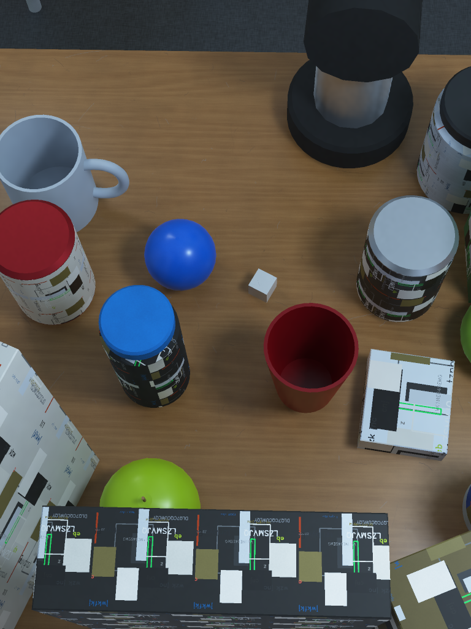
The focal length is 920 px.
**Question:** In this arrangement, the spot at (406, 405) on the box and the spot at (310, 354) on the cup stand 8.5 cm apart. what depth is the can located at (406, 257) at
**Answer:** 65.4 cm

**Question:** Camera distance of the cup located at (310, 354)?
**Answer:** 72 cm

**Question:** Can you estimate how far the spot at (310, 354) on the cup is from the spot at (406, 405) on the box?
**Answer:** 8.5 cm

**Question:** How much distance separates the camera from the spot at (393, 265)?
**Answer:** 65.3 cm

